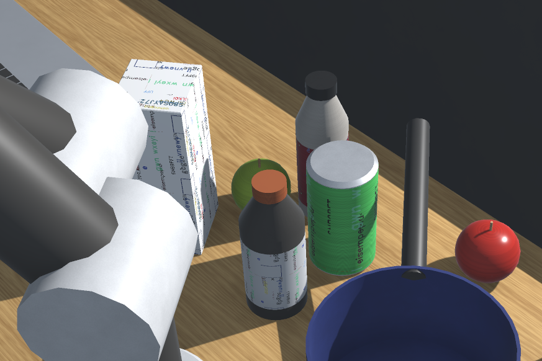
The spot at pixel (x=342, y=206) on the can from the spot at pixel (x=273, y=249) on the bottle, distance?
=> ~8 cm
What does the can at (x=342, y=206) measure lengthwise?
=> ~13.2 cm
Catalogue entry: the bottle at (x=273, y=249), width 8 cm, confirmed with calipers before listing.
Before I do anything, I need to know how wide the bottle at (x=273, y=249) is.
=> 8 cm
